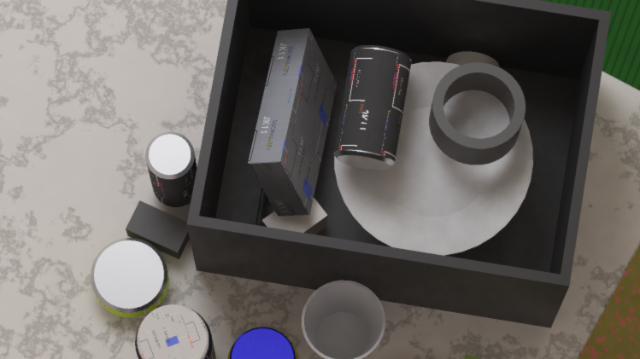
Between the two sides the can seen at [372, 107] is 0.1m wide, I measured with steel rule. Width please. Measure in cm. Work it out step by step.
Actual size: about 10.0 cm, as given
No estimate is needed, so the answer is 10.0 cm.
